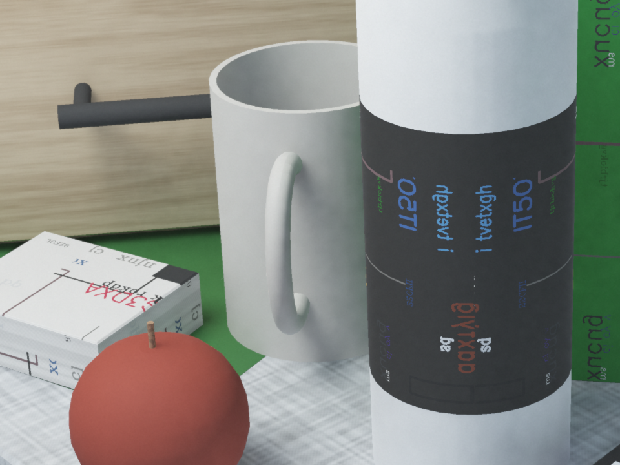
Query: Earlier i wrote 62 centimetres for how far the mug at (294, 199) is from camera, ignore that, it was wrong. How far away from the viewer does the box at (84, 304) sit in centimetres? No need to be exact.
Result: 79
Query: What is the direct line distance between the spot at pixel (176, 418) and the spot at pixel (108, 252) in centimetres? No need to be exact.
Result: 18
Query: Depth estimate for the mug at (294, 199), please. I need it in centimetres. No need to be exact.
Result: 76
